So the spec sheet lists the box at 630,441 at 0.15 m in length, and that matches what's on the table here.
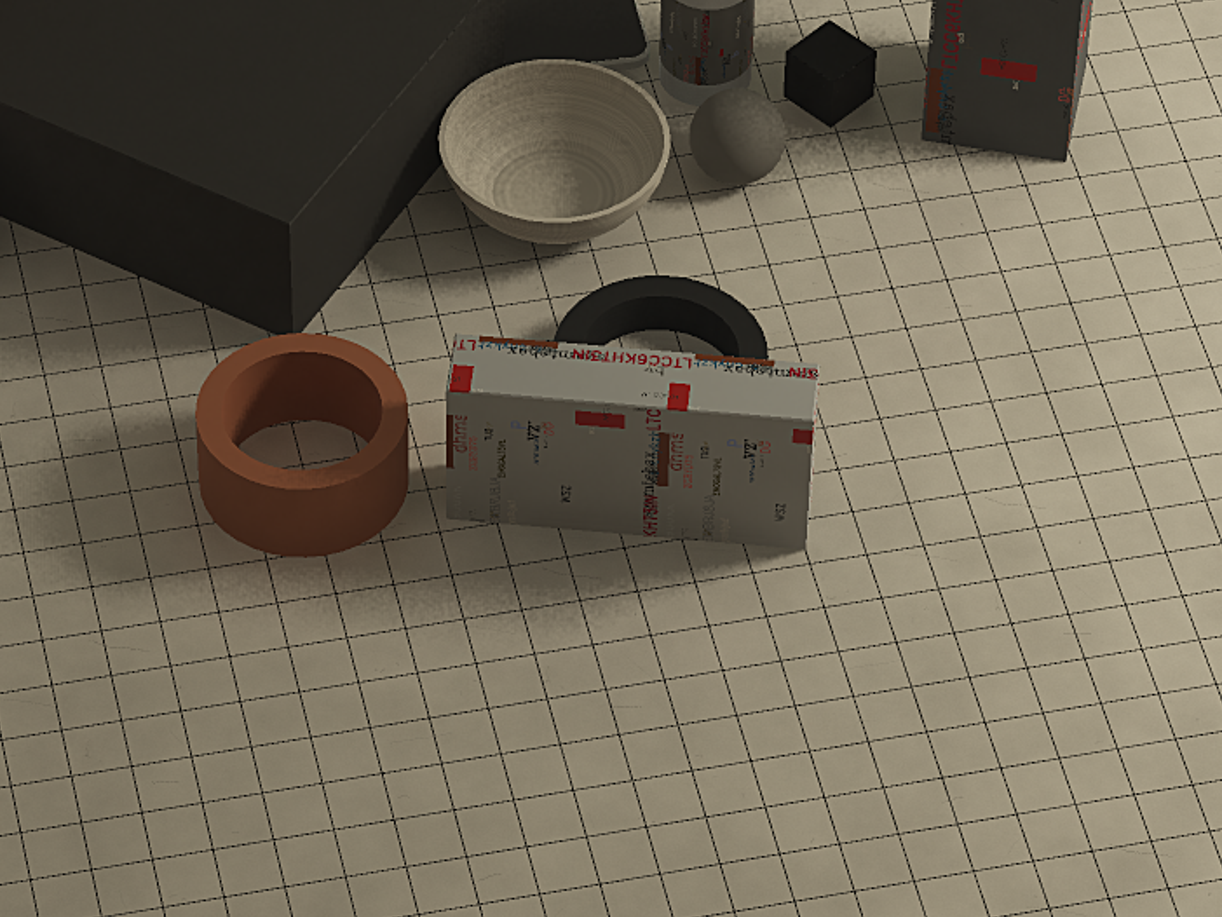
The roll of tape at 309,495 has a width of 0.09 m.
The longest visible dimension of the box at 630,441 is 0.15 m.
